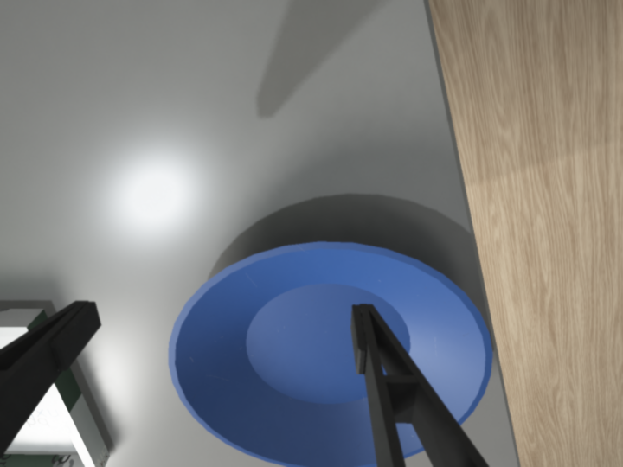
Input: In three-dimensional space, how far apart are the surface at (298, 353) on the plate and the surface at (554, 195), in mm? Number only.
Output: 1224
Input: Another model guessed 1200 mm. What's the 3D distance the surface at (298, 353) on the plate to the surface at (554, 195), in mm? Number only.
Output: 1224
